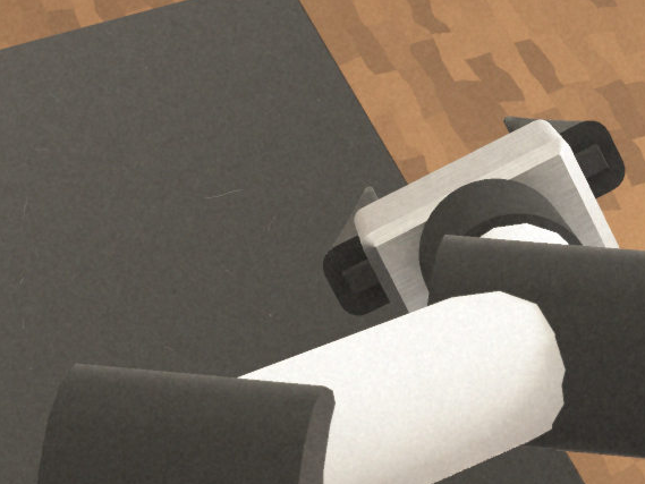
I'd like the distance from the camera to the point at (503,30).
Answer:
approximately 274.2 cm
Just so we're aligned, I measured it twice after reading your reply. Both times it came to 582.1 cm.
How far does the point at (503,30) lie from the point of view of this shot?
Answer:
582.1 cm
